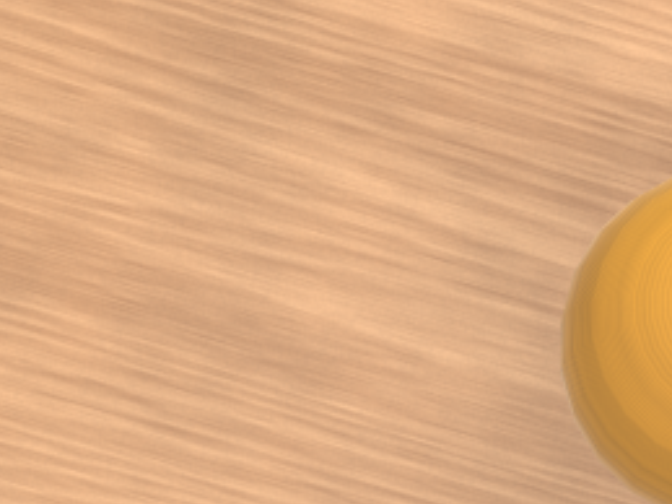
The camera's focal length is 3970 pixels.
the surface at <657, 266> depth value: 0.7 m.
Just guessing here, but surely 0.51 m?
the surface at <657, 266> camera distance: 0.7 m.
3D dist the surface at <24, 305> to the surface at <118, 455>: 0.03 m.
